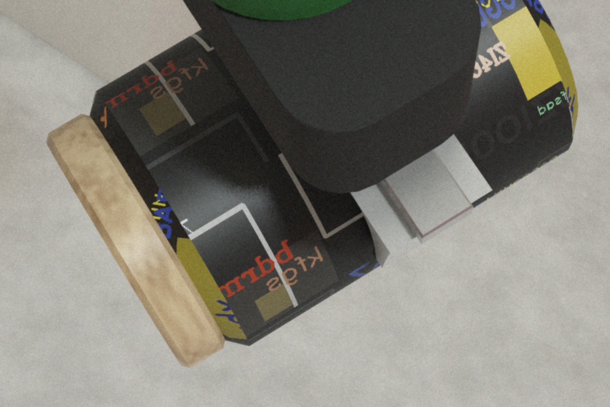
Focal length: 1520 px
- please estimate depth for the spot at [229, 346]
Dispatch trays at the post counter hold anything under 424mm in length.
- 1751mm
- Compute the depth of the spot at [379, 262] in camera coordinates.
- 424mm
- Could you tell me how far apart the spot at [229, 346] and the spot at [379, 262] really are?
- 1340mm
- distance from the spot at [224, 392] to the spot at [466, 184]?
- 1383mm
